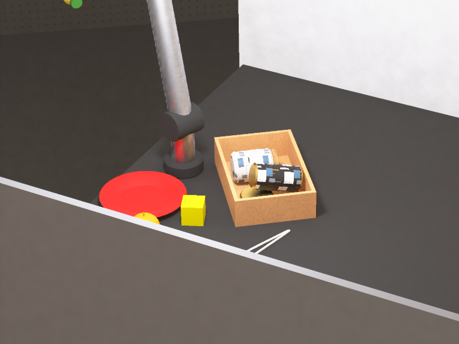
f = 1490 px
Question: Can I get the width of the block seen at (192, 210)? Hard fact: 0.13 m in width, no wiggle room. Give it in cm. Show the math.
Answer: Actual size = 13.0 cm (given)
Answer: 13.0 cm
